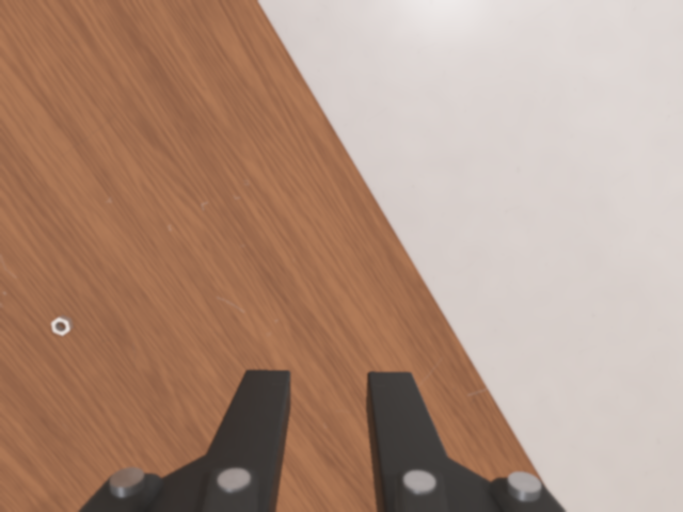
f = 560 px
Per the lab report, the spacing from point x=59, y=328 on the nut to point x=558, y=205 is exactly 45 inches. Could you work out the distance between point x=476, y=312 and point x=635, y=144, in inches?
roughly 19.9 inches
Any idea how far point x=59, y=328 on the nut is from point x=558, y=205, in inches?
45 inches
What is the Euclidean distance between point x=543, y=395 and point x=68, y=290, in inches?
roughly 50.1 inches
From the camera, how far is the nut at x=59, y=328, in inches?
roughly 13.2 inches
